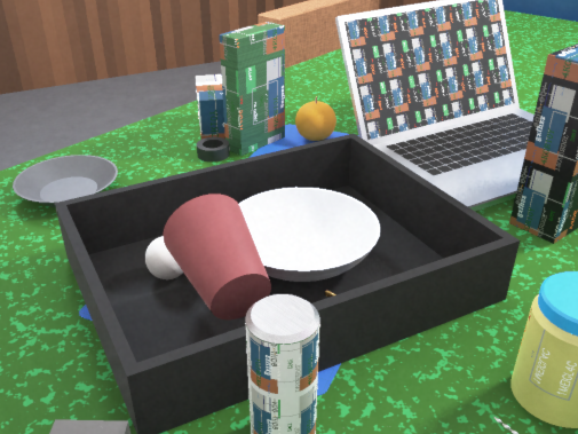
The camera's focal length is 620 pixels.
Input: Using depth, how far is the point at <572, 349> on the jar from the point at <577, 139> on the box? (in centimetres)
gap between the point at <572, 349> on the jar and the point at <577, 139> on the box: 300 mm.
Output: 30 cm
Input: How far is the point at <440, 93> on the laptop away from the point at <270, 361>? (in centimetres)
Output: 71.2 cm
